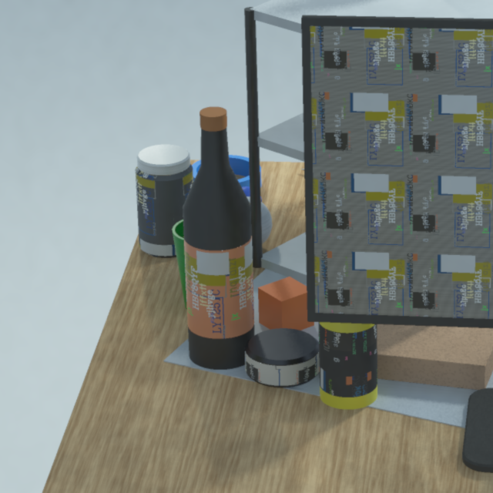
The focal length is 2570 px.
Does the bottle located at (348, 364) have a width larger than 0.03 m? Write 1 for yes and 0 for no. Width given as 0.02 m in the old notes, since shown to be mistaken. 1
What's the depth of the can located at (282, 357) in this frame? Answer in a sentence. The can located at (282, 357) sits about 2.87 m away.
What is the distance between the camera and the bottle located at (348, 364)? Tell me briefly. Estimated at 2.8 m.
